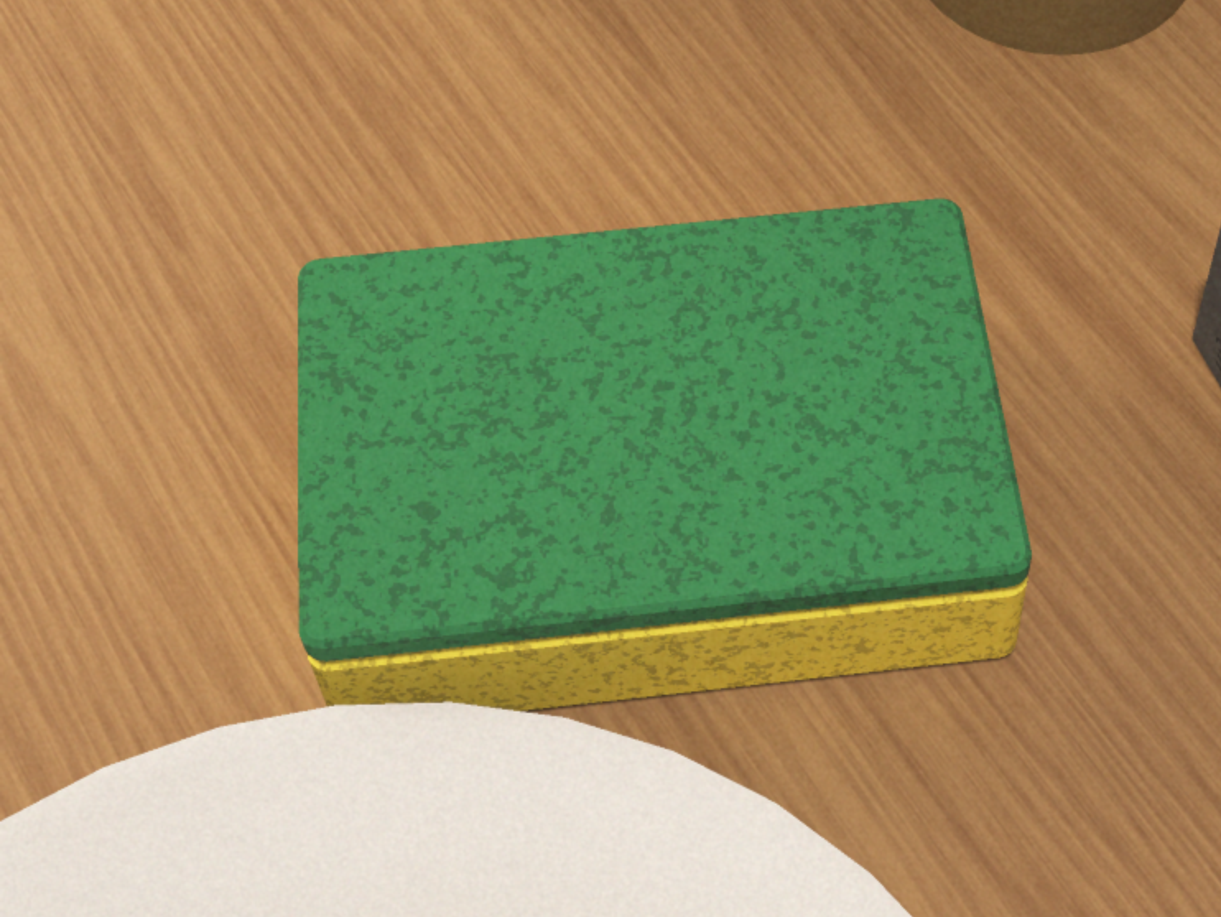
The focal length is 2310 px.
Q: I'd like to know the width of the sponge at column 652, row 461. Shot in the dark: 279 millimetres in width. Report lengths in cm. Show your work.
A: Distance ≈ 35.8 cm
Opposite edges: (629, 230), (674, 692)
Size in the image = √((674 − 629)² + (692 − 230)²) = 464 px
Real size = distance × size in the image ÷ focal length = 35.8 × 464 ÷ 2310 = 7.2 cm
